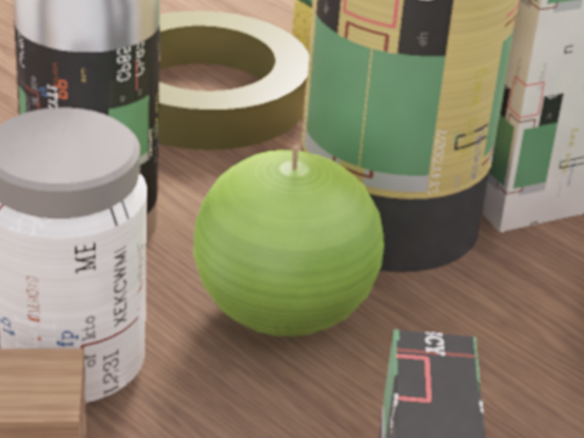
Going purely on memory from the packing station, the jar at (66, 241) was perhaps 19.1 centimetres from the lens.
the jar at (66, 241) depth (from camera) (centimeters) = 48.4
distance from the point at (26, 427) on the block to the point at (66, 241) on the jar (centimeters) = 6.6
